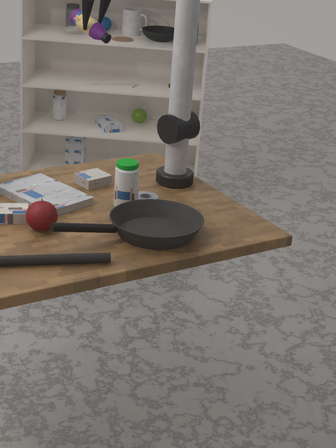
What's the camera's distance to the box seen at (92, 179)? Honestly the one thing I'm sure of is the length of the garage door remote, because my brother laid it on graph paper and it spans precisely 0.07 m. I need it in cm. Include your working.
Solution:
Real span ≈ 10.5 cm
Edges: (75, 182), (111, 175)
Apparent span = √((111 − 75)² + (182 − 175)²) = 37 px
Focal length ≈ 870 px
Depth = focal length × real span ÷ apparent span = 870 × 10.5 ÷ 37 = 246.9 cm
